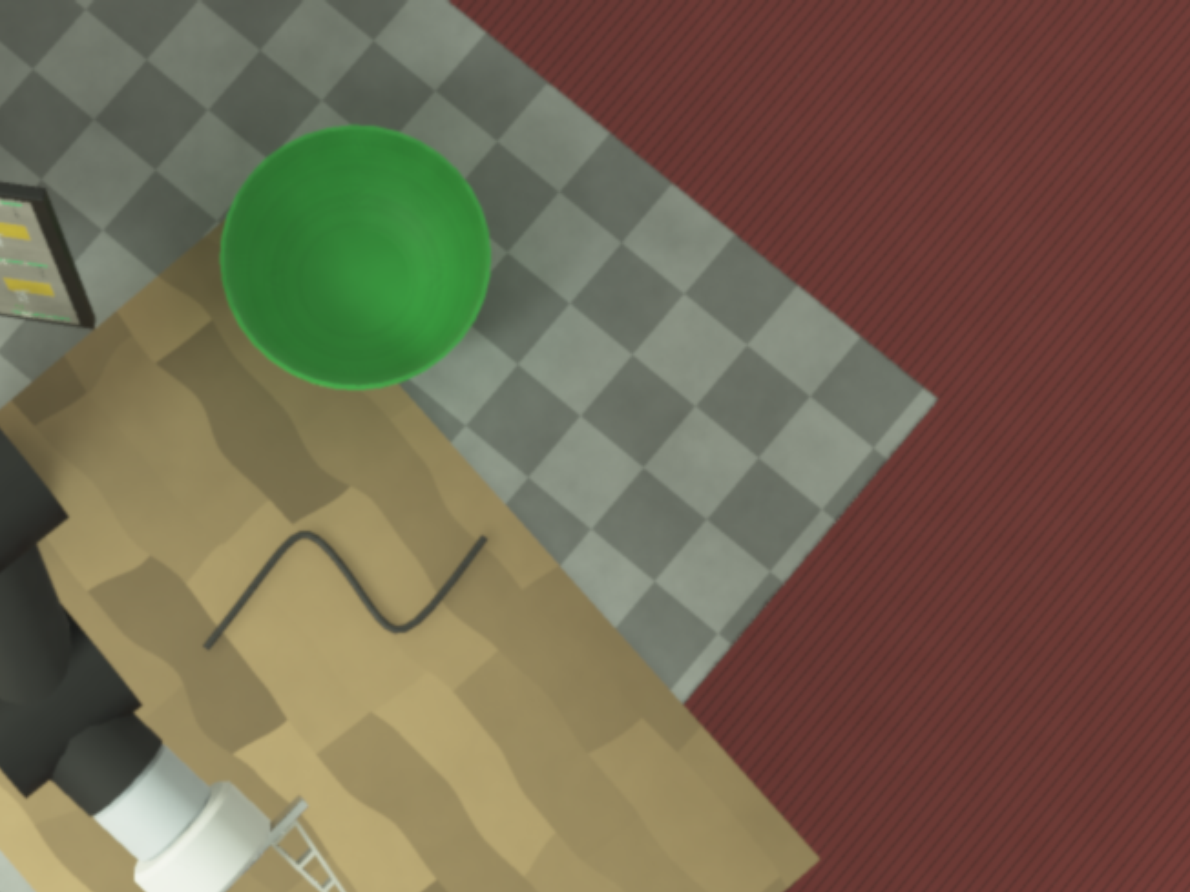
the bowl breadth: 0.19 metres
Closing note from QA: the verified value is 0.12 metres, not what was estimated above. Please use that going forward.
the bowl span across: 0.12 metres
